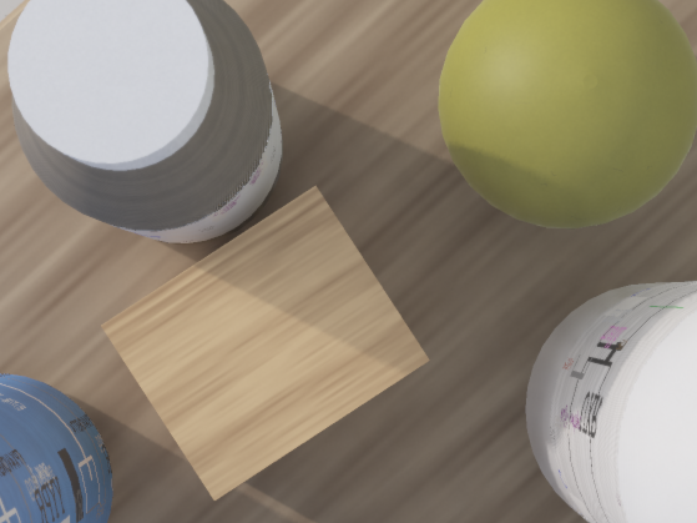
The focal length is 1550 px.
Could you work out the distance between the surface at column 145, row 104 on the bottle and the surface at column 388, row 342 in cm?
10.3 centimeters
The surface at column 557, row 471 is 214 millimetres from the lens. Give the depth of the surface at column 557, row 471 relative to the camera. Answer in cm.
21.4 centimeters
